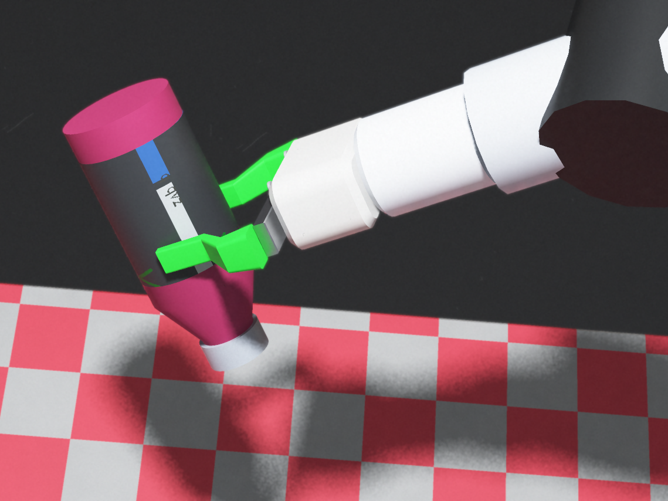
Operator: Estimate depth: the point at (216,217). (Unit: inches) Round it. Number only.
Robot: 29
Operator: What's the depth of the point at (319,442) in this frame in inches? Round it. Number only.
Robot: 40
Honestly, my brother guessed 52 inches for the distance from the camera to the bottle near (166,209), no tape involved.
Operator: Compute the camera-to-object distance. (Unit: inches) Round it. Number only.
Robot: 29
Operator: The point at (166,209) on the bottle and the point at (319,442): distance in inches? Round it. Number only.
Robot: 13
